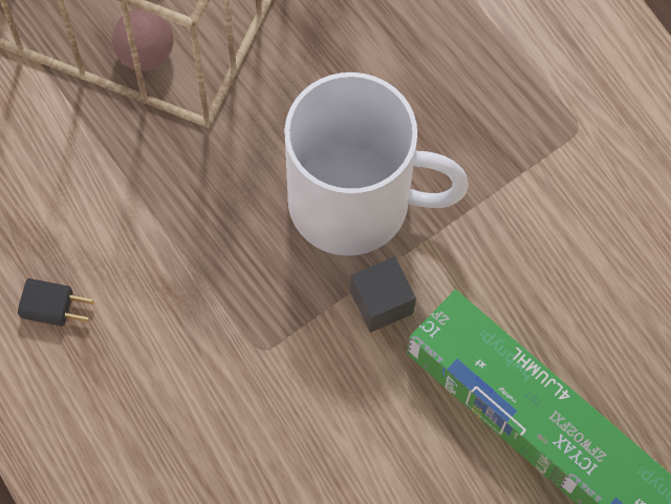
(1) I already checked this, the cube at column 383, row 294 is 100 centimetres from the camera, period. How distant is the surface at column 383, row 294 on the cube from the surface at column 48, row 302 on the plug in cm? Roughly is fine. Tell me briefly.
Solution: Straight line: 21 centimetres.
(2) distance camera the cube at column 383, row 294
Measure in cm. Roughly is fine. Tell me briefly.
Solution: 100 centimetres, going by the figure you gave.
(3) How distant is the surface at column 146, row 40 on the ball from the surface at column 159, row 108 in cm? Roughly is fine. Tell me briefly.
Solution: 5 centimetres
